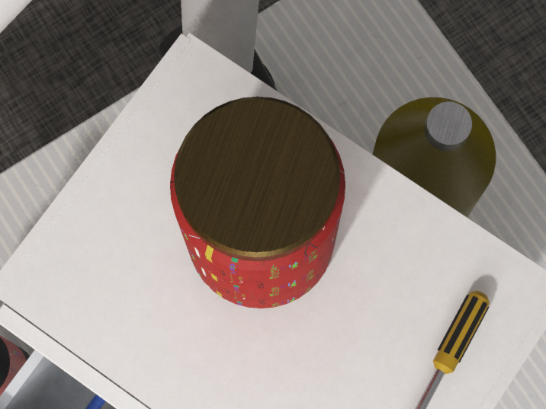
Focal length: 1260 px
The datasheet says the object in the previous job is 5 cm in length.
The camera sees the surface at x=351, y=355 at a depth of 75 cm.
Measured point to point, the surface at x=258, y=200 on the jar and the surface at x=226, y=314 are 15.7 cm apart.
